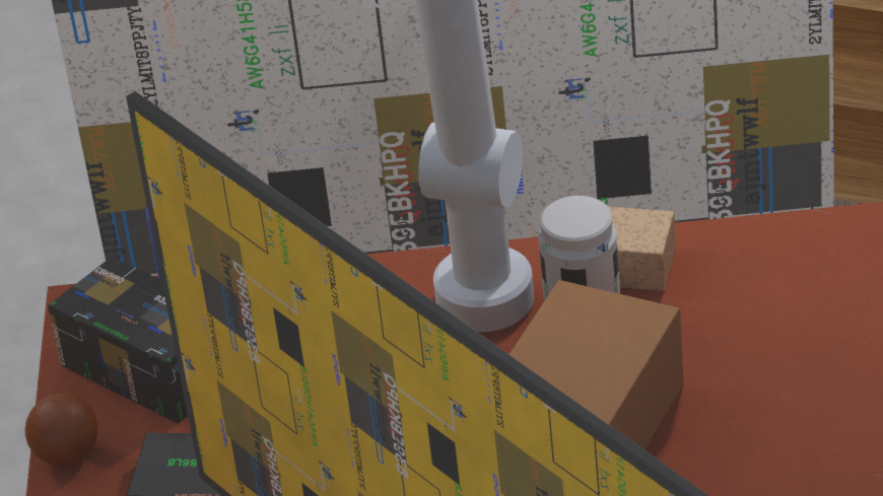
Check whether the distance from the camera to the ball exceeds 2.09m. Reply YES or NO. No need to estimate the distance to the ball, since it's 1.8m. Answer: NO
